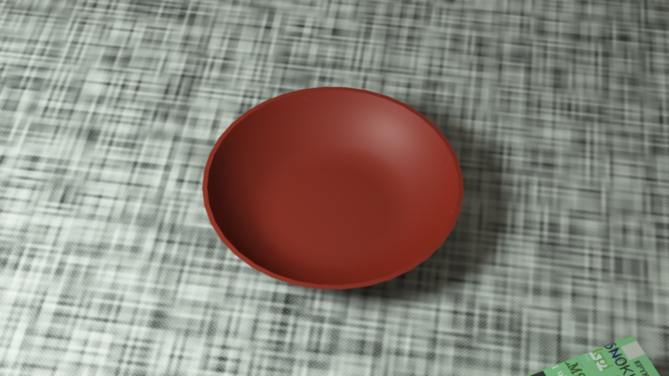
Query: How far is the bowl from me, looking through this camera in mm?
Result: About 749 mm from the camera.
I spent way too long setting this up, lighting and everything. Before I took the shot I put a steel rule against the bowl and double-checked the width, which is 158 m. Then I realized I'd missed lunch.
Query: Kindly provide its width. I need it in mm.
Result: I think there's been a mix-up: it looks like 158 mm, not 158 m.
